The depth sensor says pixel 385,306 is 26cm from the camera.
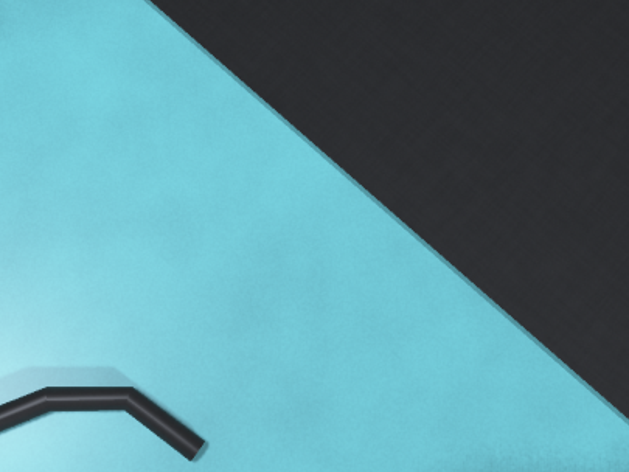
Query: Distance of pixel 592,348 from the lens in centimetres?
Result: approx. 106.7cm
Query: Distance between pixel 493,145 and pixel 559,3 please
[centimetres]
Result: approx. 20.6cm
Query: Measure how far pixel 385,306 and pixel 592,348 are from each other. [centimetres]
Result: approx. 86.1cm
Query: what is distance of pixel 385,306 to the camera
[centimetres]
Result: 26cm
